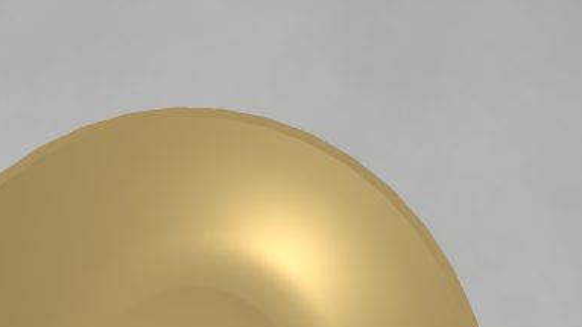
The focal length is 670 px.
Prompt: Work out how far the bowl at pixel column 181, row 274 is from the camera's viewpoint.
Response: Around 8.6 inches.

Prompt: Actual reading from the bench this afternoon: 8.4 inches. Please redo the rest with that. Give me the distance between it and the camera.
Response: 8.4 inches.

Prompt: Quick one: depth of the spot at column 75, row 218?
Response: Around 7.8 inches.

